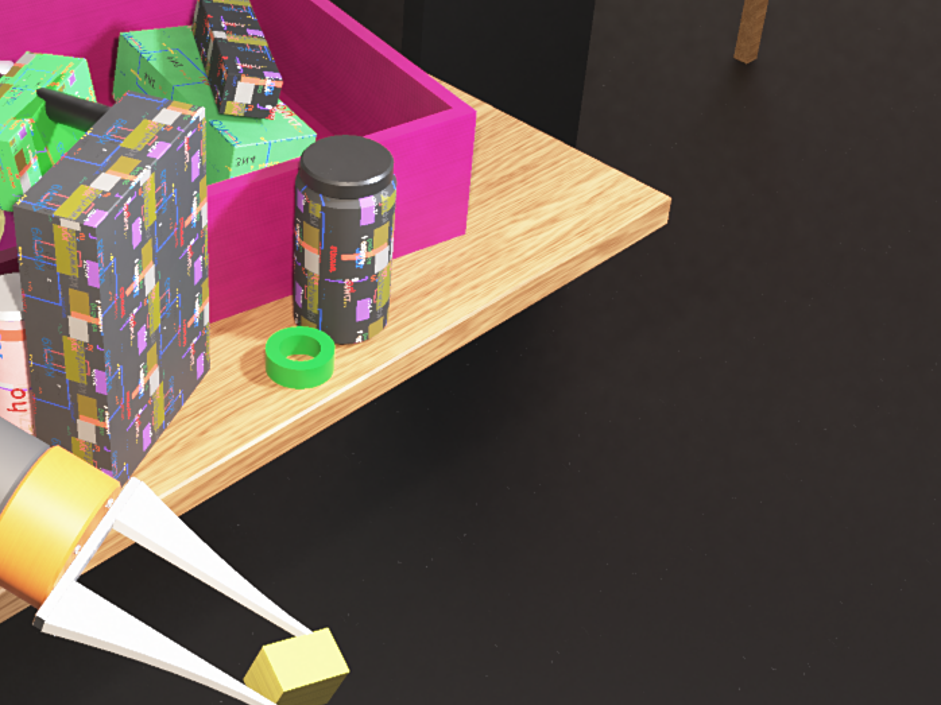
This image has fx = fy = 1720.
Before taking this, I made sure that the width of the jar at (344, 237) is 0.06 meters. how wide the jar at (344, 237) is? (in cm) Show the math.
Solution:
True size ≈ 6.0 cm (your figure)
No estimate is needed, so the answer is 6.0 cm.
